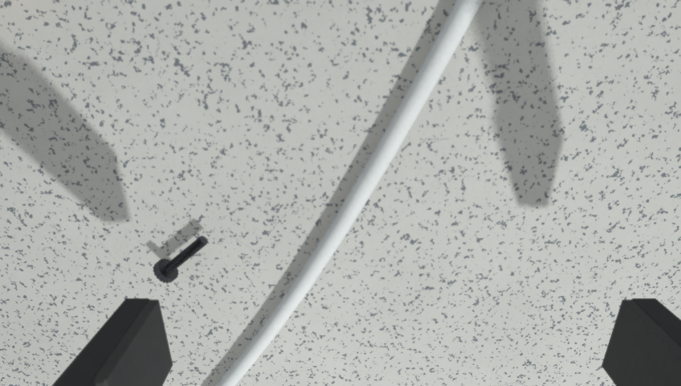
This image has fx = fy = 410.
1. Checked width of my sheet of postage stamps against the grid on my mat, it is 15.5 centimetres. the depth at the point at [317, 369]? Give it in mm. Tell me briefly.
142 mm or so.
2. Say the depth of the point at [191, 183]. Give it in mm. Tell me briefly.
That's 113 mm.
